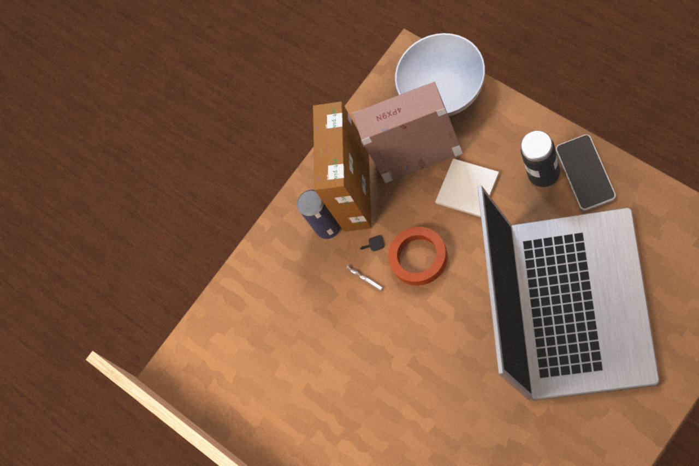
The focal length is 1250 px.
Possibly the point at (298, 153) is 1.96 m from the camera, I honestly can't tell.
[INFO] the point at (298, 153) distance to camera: 3.41 m
